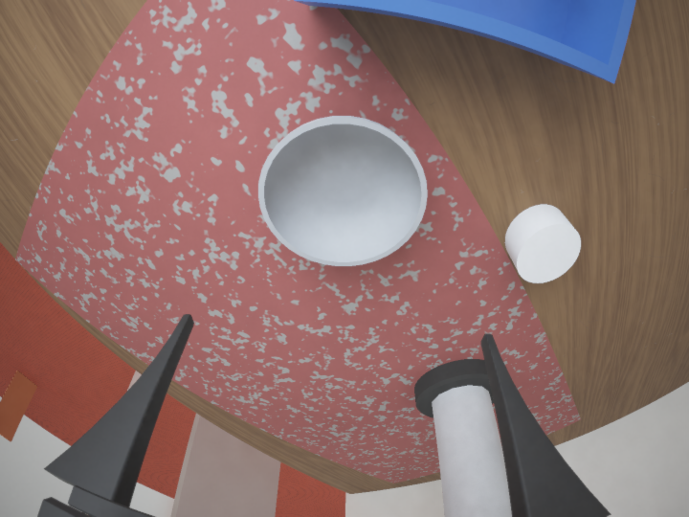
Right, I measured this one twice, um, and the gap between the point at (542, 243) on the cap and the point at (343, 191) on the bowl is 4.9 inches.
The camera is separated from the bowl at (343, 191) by 7.7 inches.
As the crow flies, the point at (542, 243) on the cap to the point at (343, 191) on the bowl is 4.9 inches.
